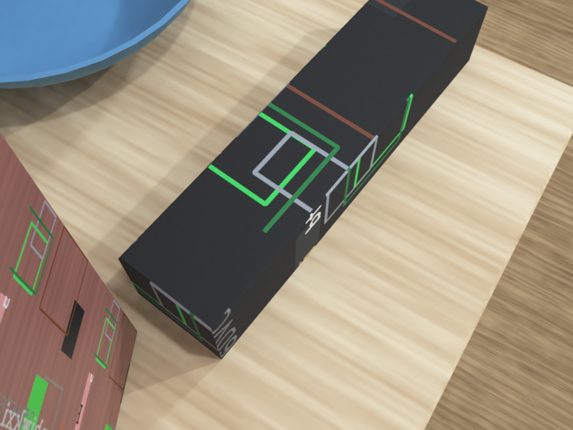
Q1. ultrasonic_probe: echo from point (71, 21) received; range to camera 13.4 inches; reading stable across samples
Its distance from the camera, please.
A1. 13.4 inches

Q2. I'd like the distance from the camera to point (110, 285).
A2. 10.9 inches

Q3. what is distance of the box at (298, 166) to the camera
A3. 10.2 inches

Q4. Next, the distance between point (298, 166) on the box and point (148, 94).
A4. 4.1 inches

